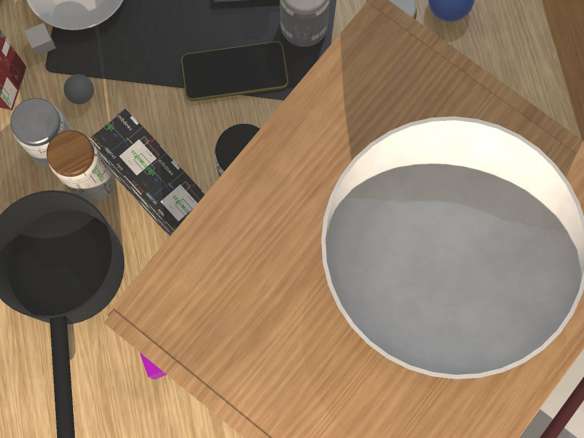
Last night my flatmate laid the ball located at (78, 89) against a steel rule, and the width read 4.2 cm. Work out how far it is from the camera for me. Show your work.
Real size = 4.2 cm, as given
Edge pixels: (65, 82), (92, 96)
Size in pixels = sqrt((92 - 65)**2 + (96 - 82)**2) = 30 px
Focal length ~ 990 px
Distance from the camera = focal length * real size / size in pixels = 990 * 4.2 / 30 = 138.6 cm
